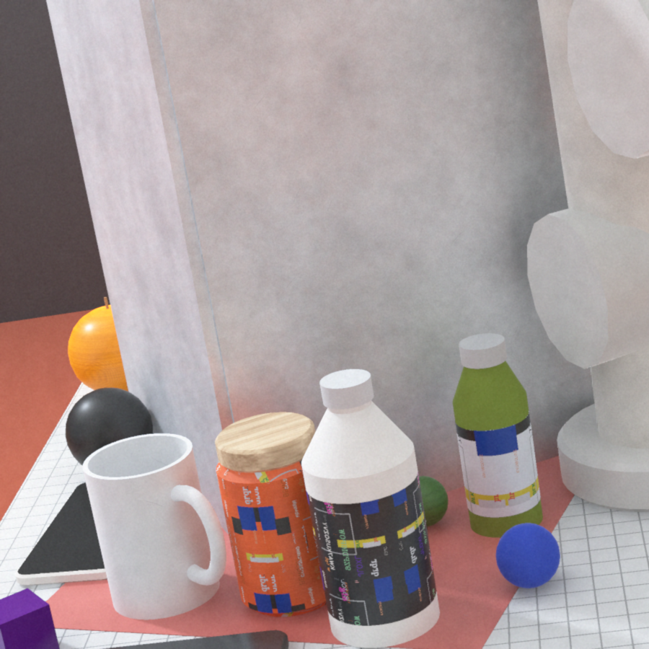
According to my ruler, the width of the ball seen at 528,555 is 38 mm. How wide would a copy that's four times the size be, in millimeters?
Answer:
That comes to 152 mm.
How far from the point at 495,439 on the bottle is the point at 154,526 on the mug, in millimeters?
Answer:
Measured point to point, the point at 154,526 on the mug and the point at 495,439 on the bottle are 219 mm apart.
